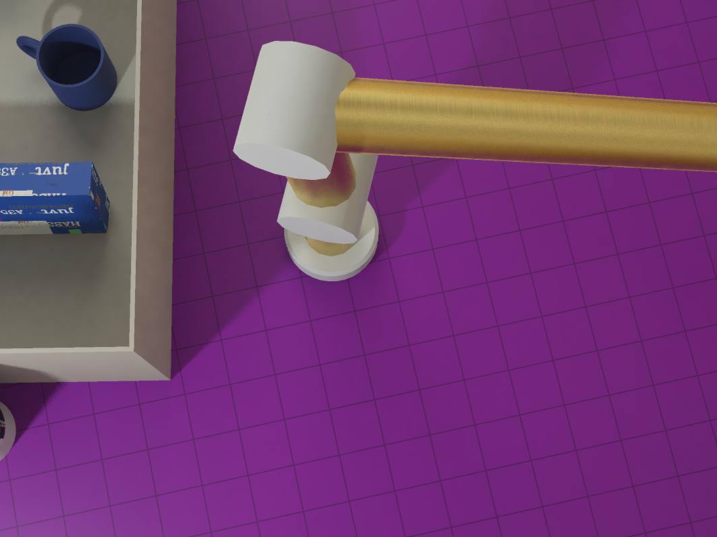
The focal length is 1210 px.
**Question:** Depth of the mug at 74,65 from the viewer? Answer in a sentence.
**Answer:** The camera sees the mug at 74,65 at a depth of 1375 millimetres.

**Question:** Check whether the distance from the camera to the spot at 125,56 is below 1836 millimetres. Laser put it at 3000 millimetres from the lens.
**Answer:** No

